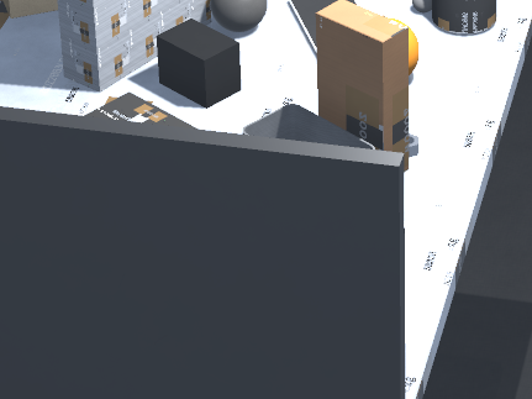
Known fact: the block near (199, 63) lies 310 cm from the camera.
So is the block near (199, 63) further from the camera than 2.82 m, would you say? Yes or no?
Yes.

